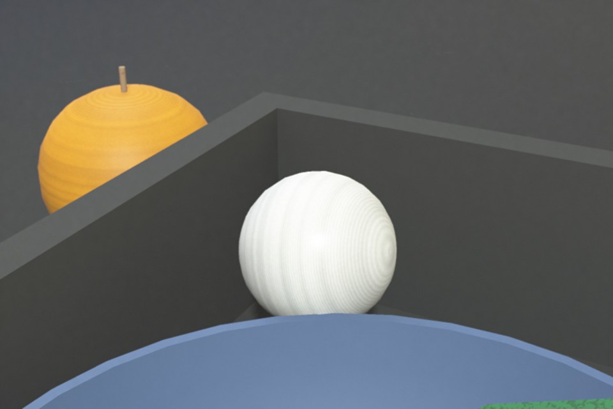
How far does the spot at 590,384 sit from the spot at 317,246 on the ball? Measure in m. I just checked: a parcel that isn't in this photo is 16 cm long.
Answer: 0.072 m
